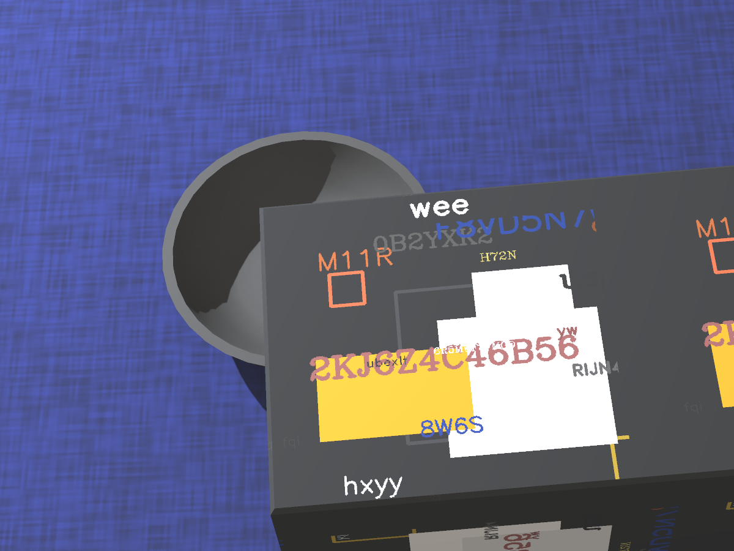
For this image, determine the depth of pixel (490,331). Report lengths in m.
0.289 m or so.
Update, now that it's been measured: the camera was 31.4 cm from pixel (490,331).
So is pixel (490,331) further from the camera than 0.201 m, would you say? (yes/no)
Yes.
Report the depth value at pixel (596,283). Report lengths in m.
0.318 m.
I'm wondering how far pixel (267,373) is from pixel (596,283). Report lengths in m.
0.065 m
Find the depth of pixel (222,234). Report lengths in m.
Depth: 0.53 m.
